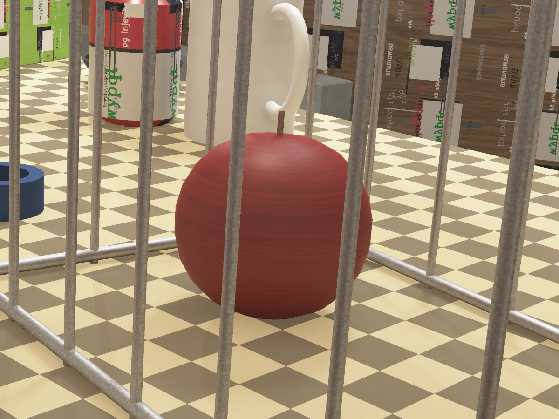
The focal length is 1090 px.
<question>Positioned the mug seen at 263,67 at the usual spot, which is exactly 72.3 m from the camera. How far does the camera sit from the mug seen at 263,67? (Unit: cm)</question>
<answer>It looks closer to 72.3 cm, so I'd double-check that 72.3 m.</answer>
